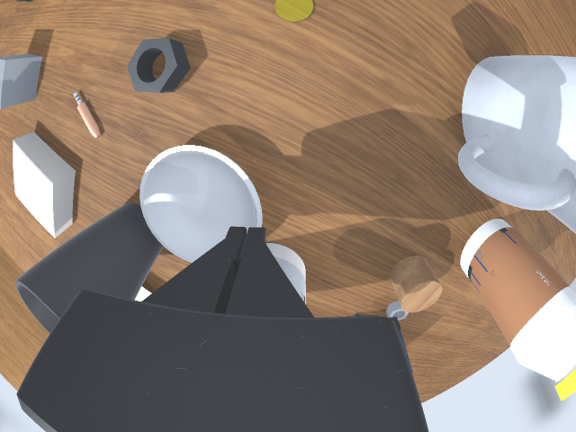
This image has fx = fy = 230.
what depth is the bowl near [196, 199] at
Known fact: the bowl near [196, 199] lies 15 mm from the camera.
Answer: That 15 mm doesn't fit this picture. I'd estimate 14.8cm.
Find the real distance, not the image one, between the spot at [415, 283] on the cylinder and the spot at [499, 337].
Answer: 35.1cm
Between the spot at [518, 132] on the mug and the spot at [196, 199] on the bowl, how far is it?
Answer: 19.3cm
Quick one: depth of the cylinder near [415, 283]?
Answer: 14.4cm
